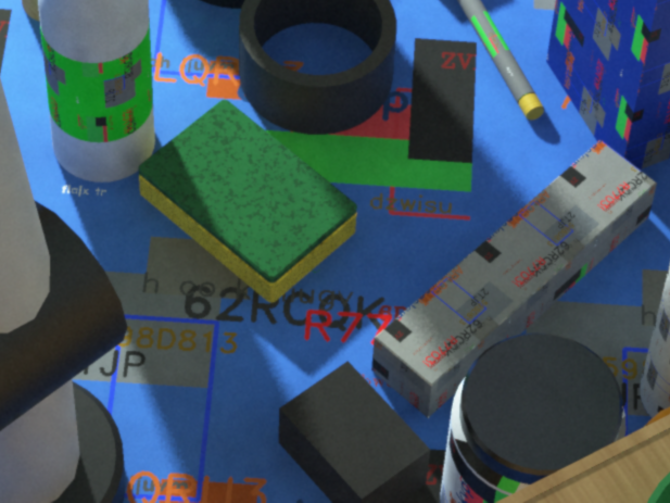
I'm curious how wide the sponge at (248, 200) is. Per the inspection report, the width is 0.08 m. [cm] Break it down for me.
Actual size = 8.0 cm (your figure)
So the width is 8.0 cm.
